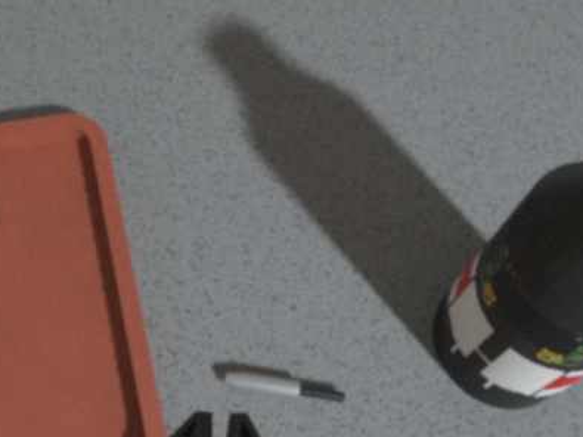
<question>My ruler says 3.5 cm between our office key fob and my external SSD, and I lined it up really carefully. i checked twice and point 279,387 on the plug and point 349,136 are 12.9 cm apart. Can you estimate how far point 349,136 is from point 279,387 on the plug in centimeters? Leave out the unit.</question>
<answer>12.9</answer>
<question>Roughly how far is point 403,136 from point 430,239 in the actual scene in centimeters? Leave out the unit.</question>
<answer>5.6</answer>
